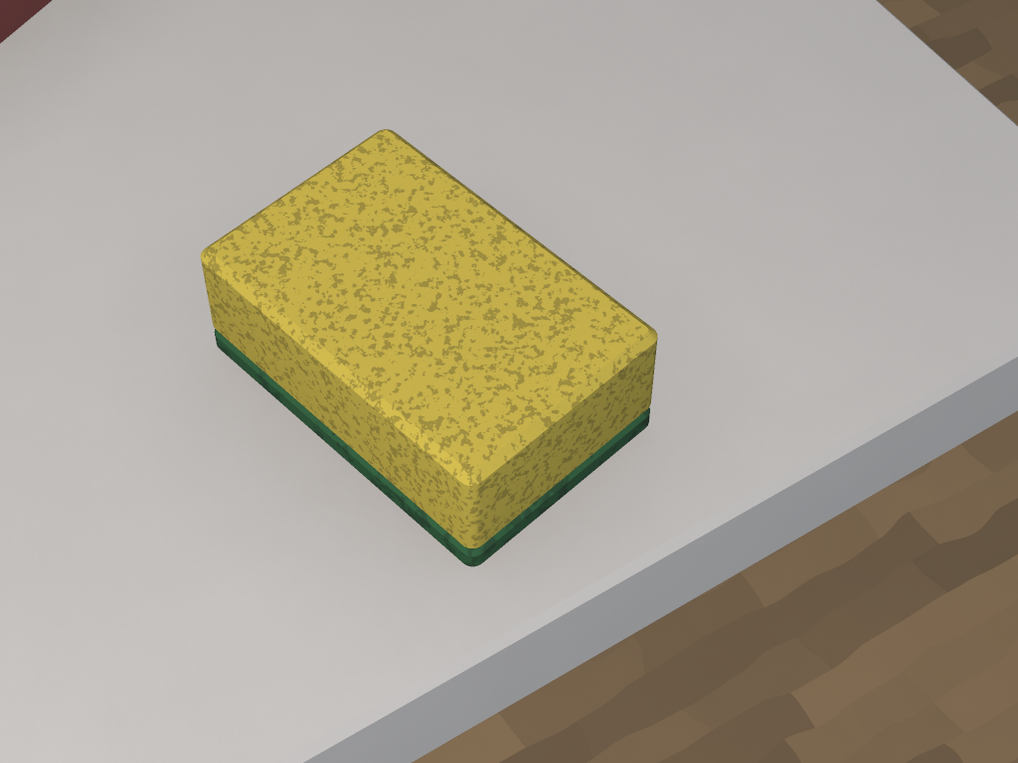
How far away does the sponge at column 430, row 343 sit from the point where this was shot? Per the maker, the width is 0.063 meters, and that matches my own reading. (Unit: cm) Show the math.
Physical size = 6.3 cm, as given
Edge pixels: (330, 446), (522, 228)
Apparent size = sqrt((522 - 330)^2 + (446 - 228)^2) = 290 px
Focal length ≈ 1970 px
Distance from the camera = focal length * physical size / apparent size = 1970 * 6.3 / 290 = 42.8 cm
